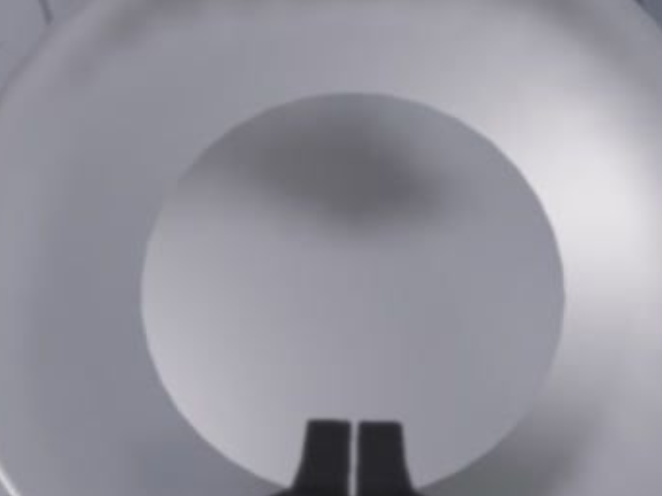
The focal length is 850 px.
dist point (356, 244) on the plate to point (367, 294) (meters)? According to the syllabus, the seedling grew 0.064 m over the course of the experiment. 0.015 m
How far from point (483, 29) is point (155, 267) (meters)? 0.106 m
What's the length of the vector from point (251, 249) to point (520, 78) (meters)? 0.083 m
